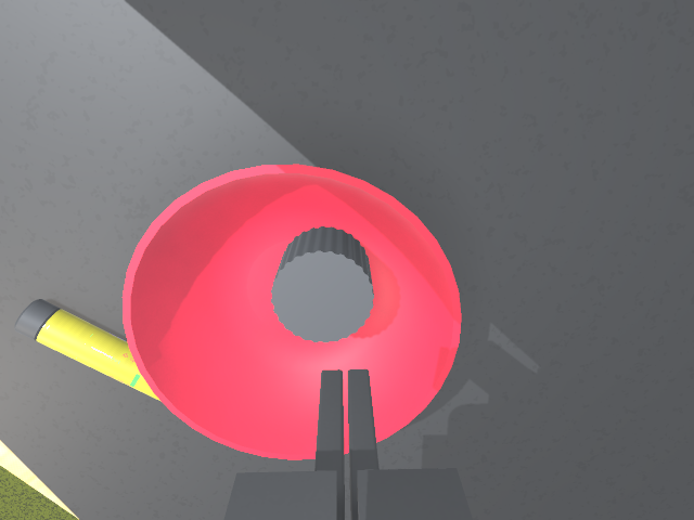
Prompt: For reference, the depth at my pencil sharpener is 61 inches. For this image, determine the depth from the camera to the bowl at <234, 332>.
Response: 8.2 inches.

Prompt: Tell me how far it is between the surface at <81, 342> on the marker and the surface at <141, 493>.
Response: 4.5 inches.

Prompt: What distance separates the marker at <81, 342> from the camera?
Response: 7.9 inches.

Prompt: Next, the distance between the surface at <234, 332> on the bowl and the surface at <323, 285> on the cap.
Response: 2.6 inches.

